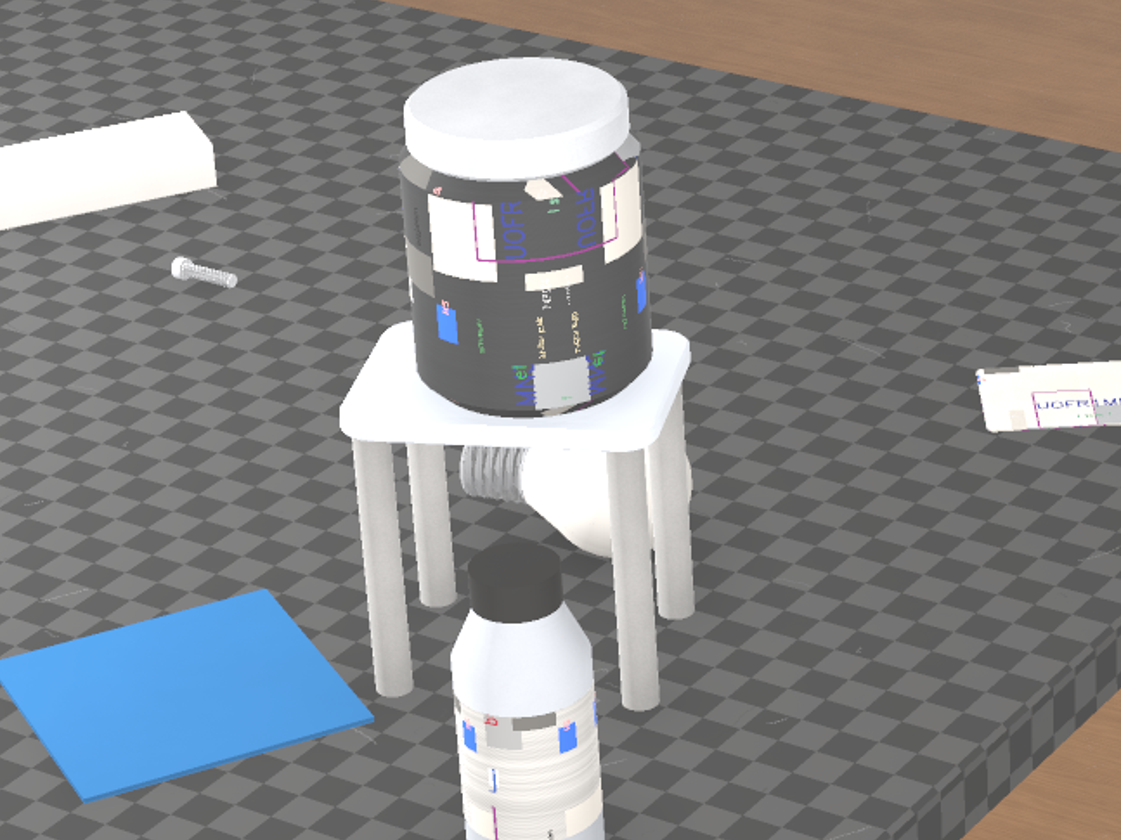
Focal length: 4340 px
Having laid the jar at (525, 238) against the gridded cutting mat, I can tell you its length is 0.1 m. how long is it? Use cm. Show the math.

Real size ~ 10.0 cm (your figure)
No estimate is needed, so the answer is 10.0 cm.
